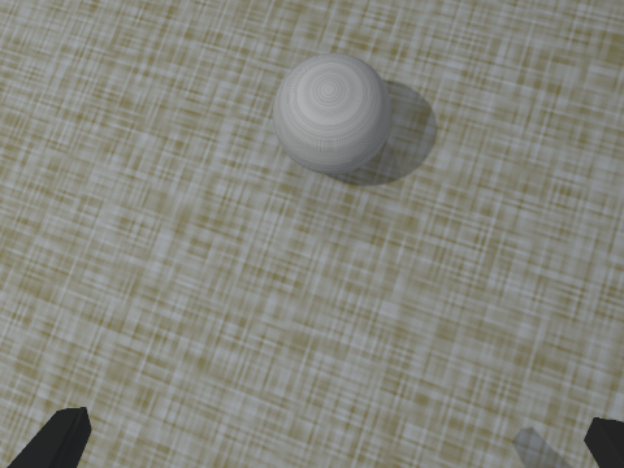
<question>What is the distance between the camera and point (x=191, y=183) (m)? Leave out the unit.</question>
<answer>0.28</answer>
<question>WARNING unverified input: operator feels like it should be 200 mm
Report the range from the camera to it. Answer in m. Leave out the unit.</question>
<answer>0.28</answer>
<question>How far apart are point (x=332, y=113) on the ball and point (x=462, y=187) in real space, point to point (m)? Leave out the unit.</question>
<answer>0.087</answer>
